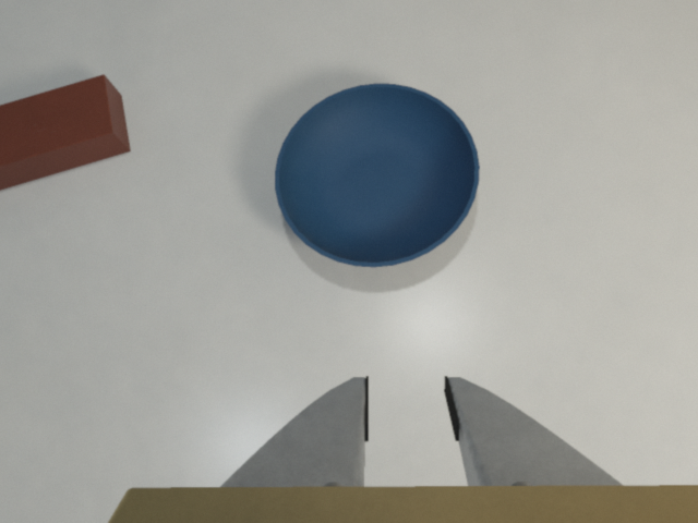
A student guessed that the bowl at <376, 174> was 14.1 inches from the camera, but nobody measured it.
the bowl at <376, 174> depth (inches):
16
